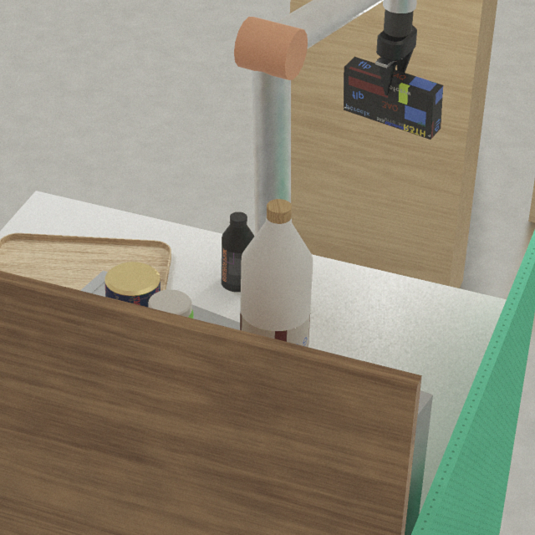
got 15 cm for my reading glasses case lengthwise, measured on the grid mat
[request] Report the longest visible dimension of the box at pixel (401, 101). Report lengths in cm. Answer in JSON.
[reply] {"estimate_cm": 18}
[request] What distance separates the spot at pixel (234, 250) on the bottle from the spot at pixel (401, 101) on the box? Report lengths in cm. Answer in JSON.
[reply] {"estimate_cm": 39}
